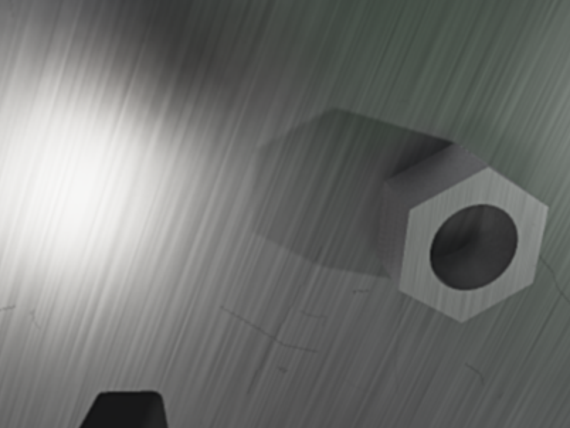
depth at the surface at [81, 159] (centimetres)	16.8
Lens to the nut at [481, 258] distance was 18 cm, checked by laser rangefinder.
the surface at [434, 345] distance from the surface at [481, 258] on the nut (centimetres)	3.4
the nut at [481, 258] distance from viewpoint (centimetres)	18
